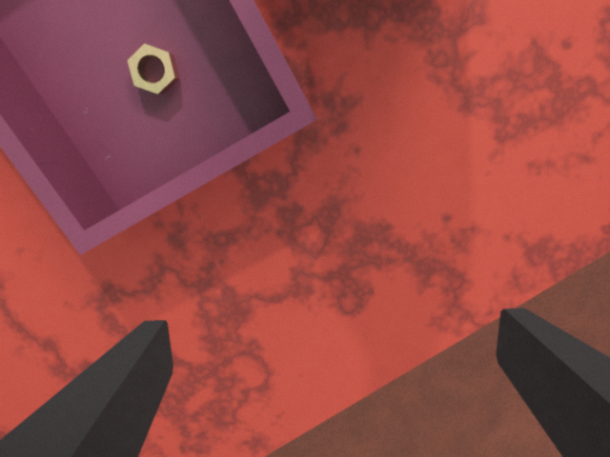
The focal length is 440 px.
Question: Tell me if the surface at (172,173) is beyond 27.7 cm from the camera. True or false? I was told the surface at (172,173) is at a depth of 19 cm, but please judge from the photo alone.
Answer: false

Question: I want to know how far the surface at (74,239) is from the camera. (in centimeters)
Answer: about 15.7 cm

